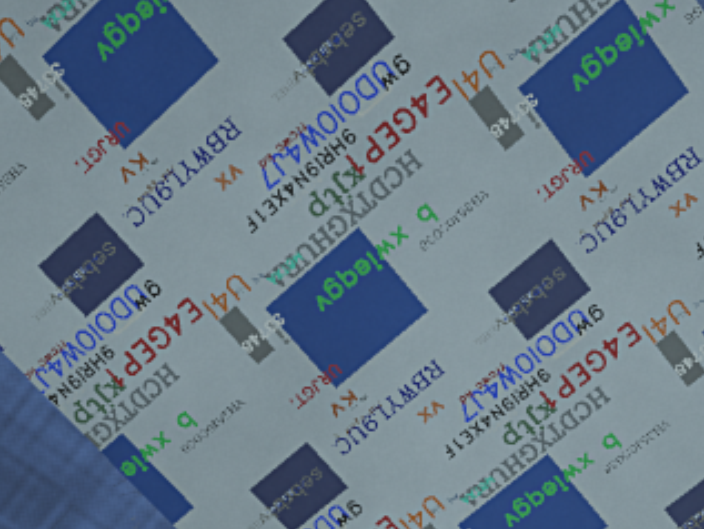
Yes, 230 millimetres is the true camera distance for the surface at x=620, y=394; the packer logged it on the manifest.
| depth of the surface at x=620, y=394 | 230 millimetres. |
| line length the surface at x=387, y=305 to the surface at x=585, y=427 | 74 millimetres. |
